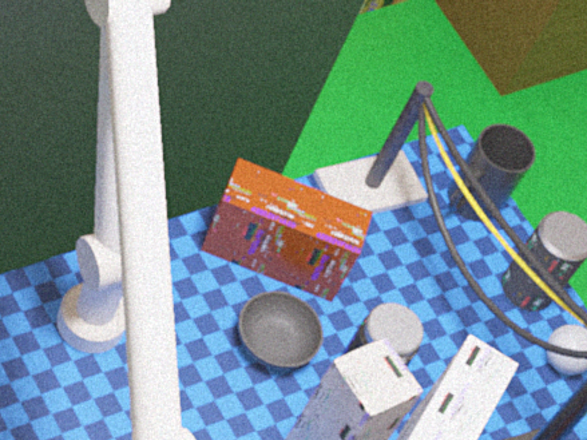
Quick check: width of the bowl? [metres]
approx. 0.09 m
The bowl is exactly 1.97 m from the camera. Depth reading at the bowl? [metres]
1.97 m
